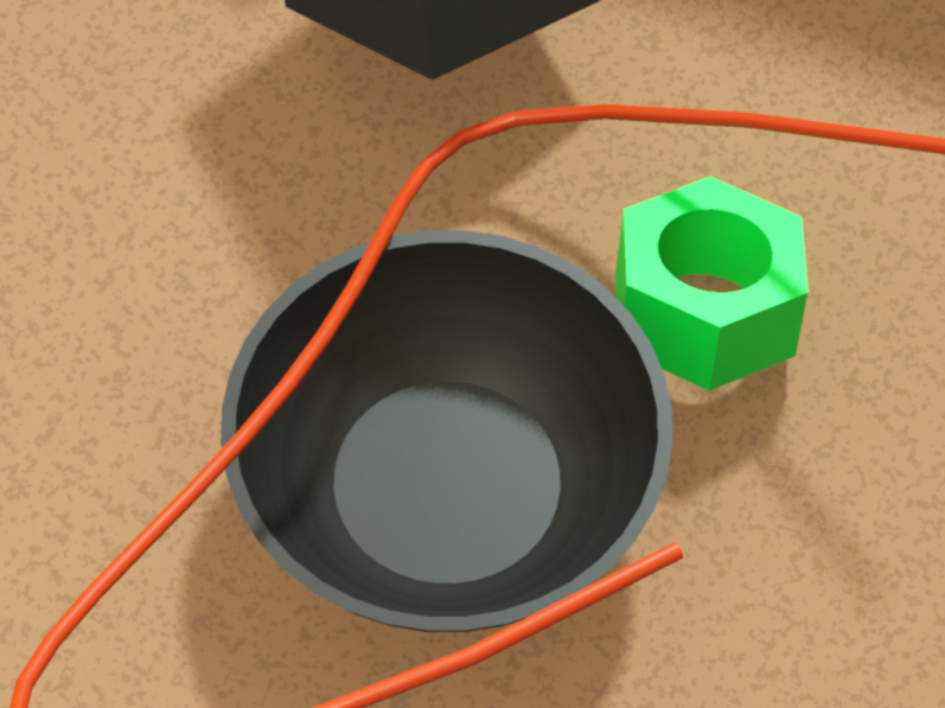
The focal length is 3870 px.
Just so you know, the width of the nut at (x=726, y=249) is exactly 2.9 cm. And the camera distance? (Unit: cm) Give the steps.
Physical size ~ 2.9 cm (your figure)
Edge pixels: (631, 313), (802, 248)
Apparent size = sqrt((802 - 631)**2 + (313 - 248)**2) = 183 px
Depth = focal length * physical size / apparent size = 3870 * 2.9 / 183 = 61.3 cm
